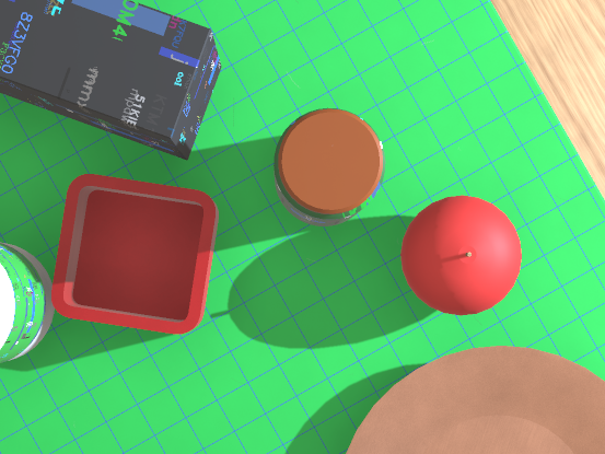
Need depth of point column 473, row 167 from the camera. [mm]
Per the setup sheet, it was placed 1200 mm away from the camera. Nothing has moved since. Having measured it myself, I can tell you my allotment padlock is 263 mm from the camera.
The camera is 1200 mm from point column 473, row 167.
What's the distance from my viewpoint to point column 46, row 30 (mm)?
1015 mm.
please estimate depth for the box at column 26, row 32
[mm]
It's 1015 mm away.
